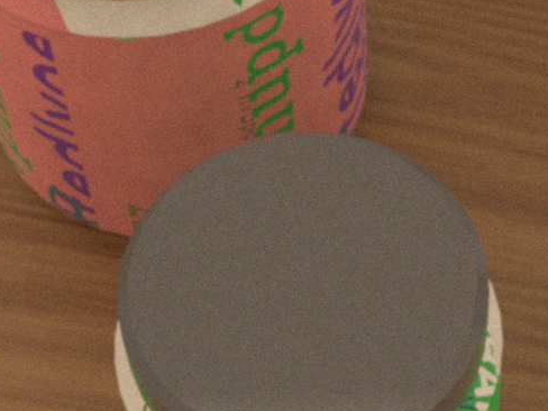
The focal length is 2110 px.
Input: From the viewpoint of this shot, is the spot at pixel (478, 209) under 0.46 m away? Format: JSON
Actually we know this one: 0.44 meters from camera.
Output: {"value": true}
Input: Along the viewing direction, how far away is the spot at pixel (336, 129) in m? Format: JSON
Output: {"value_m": 0.433}
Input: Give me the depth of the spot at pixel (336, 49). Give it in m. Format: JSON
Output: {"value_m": 0.412}
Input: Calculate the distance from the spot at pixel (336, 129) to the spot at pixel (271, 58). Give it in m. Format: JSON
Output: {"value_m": 0.044}
